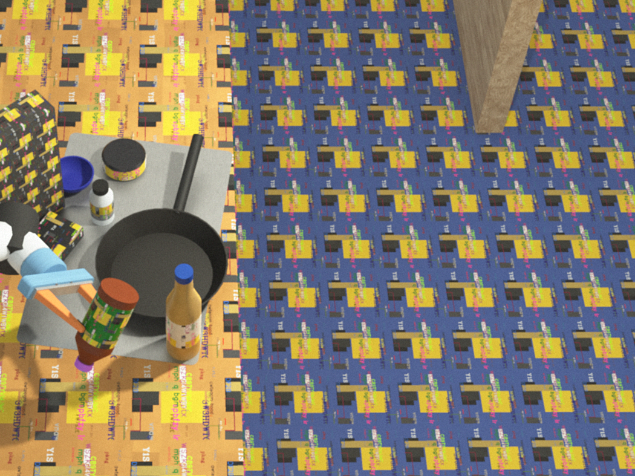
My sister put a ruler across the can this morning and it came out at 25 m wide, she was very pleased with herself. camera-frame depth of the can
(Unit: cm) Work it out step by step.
25 m can't be right, so I'll go by the picture.
True span: about 8.3 cm
Edges: (101, 159), (145, 159)
Span in the image = 145 - 101 = 44 px
Focal length: about 1350 px
Depth = focal length * true span / span in the image = 1350 * 8.3 / 44 = 254.7 cm
